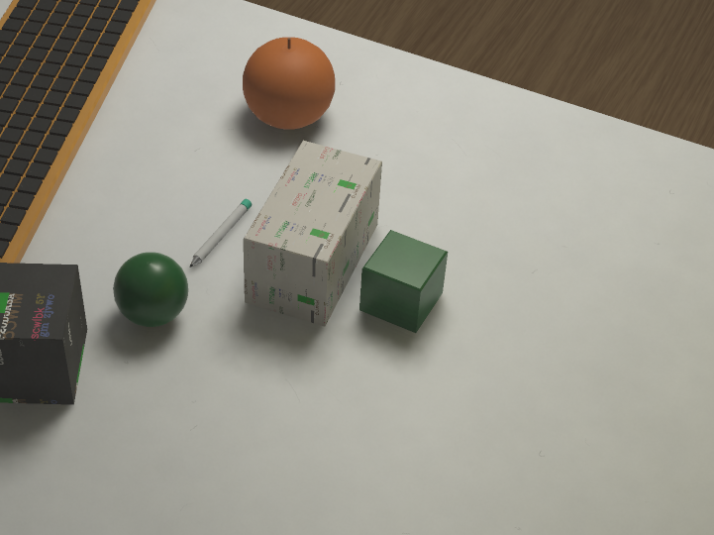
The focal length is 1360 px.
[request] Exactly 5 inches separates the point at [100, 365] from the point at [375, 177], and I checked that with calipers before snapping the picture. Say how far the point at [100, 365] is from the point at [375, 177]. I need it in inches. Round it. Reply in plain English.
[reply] No need to estimate: it's 5 inches.
